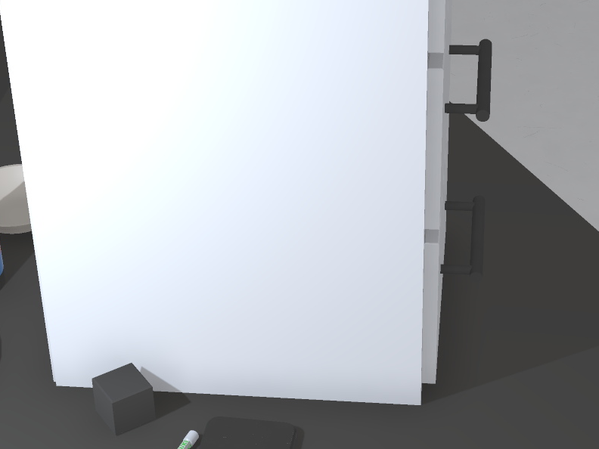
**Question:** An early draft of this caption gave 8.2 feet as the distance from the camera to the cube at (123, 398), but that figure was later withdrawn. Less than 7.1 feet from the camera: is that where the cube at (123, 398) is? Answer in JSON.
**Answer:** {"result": true}

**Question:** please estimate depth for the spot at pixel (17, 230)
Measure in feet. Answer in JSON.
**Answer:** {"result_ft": 5.2}

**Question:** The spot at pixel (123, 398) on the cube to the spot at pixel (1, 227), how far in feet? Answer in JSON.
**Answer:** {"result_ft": 1}

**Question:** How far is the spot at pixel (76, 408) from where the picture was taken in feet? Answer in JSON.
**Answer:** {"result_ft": 4.6}

